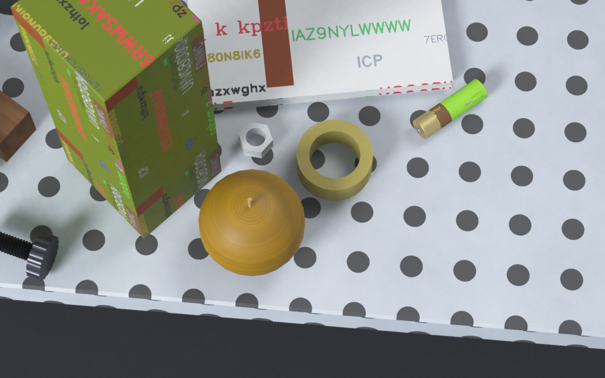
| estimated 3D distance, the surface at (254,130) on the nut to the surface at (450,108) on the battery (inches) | 4.9 |
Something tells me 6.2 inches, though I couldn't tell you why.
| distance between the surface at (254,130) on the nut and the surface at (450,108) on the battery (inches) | 4.9 |
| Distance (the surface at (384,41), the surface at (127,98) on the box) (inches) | 10.3 |
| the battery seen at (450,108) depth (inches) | 38.8 |
